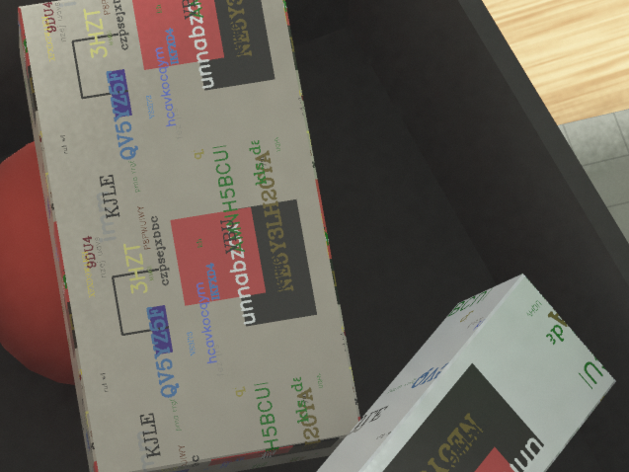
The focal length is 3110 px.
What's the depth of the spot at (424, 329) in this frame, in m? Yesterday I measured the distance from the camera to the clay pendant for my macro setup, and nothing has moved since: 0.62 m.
Roughly 1.045 m
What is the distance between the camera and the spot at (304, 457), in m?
Roughly 0.955 m
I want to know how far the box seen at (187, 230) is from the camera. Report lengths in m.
Roughly 0.906 m
